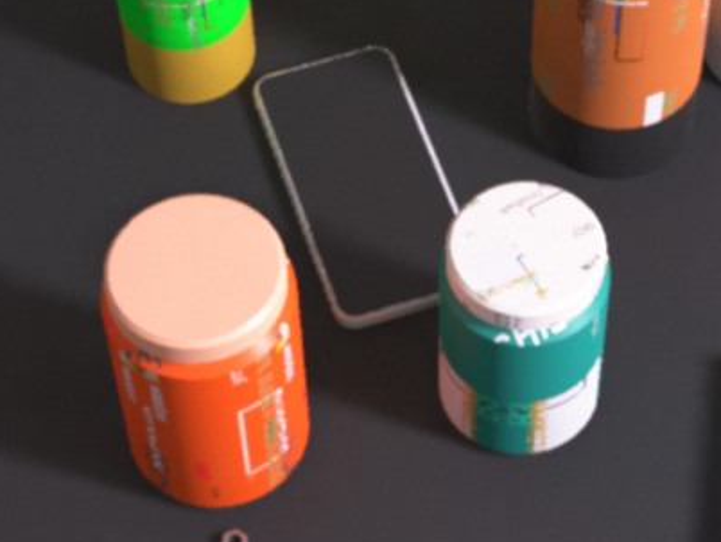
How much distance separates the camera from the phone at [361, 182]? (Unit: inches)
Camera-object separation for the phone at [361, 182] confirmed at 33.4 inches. 33.4 inches
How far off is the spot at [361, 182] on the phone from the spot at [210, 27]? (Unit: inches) Approx. 2.9 inches
